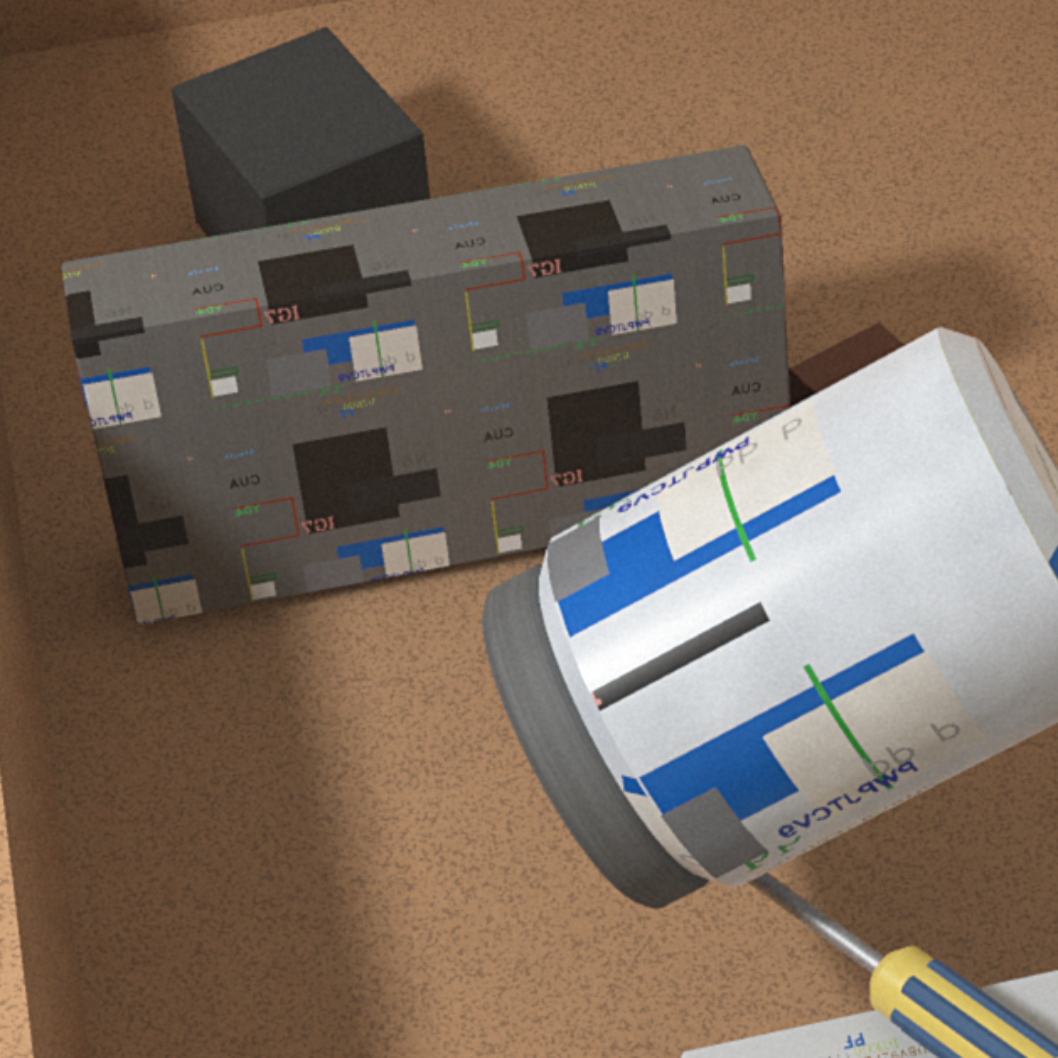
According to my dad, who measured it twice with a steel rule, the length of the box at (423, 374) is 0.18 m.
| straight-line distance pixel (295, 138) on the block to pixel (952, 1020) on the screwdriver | 0.352 m |
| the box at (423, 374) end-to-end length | 0.18 m |
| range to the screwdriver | 0.653 m |
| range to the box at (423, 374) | 0.783 m |
